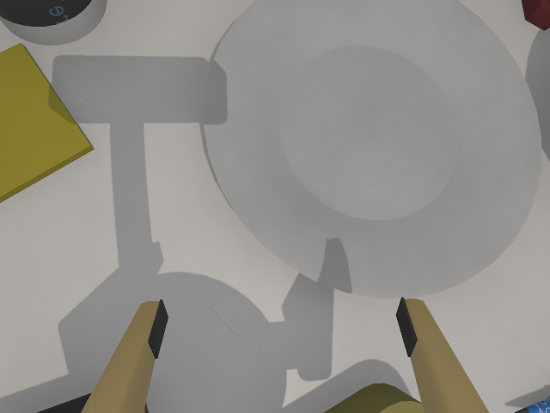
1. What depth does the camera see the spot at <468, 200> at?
20.1 centimetres.
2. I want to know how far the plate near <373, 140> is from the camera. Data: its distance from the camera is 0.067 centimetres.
About 20.7 centimetres, going by the photo. Is 0.067 centimetres a typo?
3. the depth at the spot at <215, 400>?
17.3 centimetres.
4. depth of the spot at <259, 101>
19.7 centimetres.
